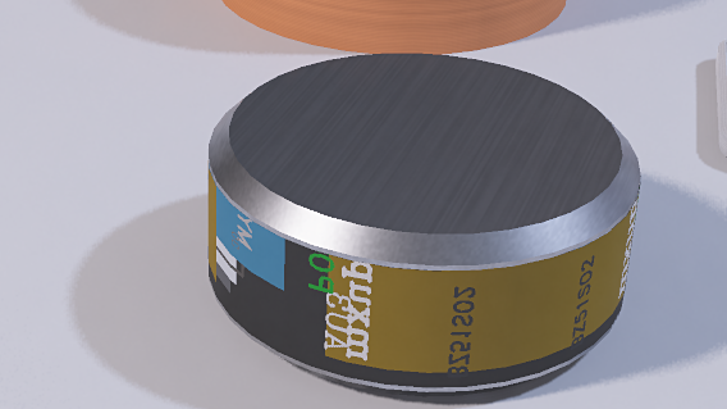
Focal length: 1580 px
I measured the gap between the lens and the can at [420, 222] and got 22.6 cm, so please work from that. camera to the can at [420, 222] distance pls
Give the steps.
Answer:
Depth ≈ 22.6 cm (as stated)
So the depth is 22.6 cm.
